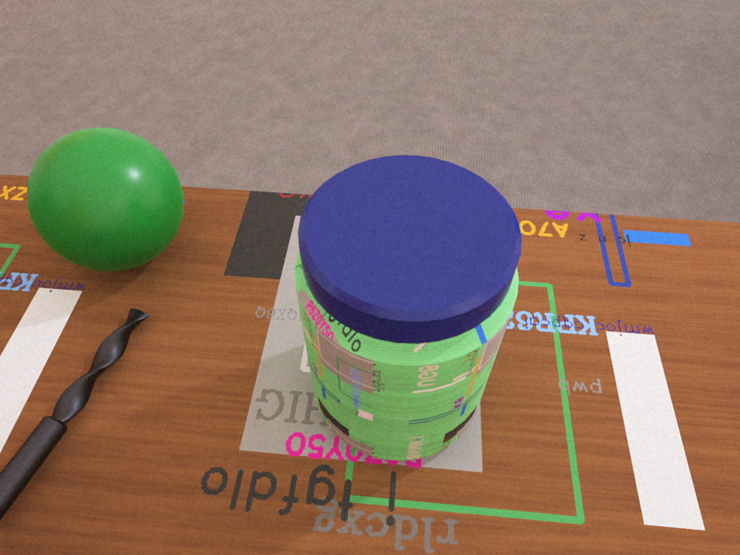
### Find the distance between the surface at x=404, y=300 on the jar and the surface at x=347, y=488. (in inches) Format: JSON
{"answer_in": 4.1}

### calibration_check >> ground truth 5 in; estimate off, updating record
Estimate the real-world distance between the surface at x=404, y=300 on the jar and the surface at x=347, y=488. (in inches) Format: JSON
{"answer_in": 5}

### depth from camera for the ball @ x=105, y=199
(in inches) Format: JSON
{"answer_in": 11.2}

